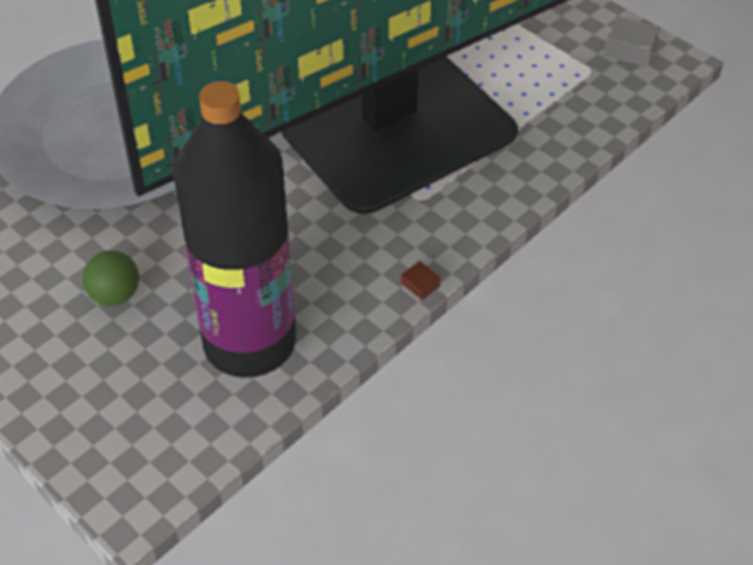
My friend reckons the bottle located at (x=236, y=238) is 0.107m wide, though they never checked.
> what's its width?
0.085m
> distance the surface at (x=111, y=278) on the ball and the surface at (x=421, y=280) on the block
0.291m
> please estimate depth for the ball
1.168m
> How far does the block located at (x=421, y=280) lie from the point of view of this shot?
1.211m
